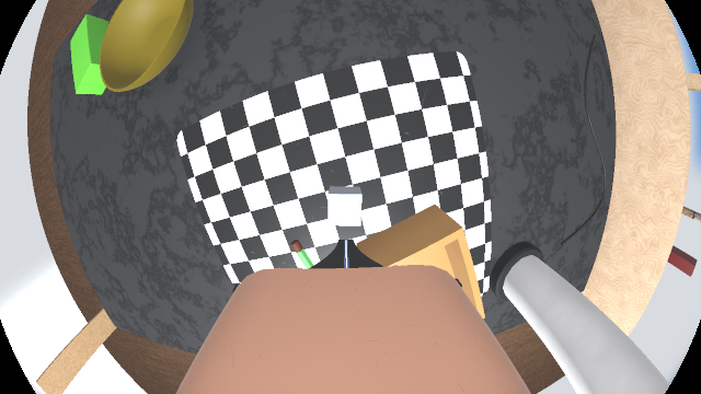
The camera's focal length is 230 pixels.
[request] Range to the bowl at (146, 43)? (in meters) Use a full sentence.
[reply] The distance from the camera to the bowl at (146, 43) is 0.164 m.
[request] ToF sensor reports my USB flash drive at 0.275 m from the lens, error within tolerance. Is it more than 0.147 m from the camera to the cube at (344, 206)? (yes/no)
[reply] yes
